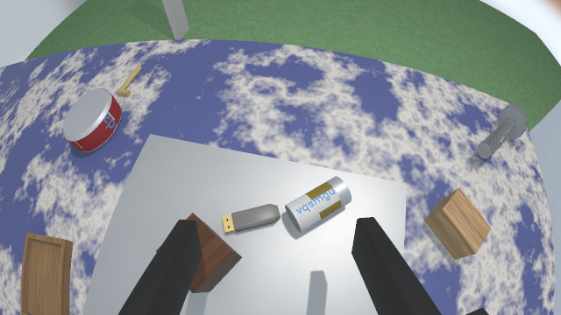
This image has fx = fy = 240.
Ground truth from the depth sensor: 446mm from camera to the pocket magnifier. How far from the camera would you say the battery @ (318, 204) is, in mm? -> 183mm
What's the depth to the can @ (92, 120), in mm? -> 223mm
